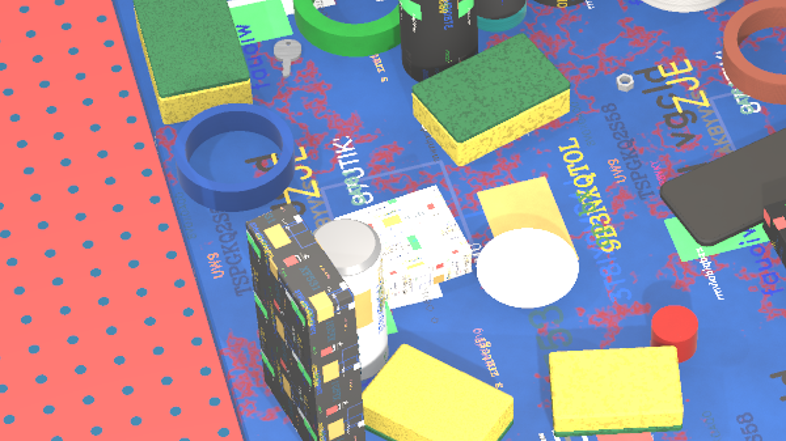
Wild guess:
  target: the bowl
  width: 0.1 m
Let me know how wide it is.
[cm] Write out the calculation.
Distance ≈ 221.7 cm
Edges: (477, 268), (578, 268)
Size in pixels = 578 - 477 = 101 px
Focal length ≈ 2900 px
Physical size = distance · size in pixels / focal length = 221.7 · 101 / 2900 = 7.7 cm
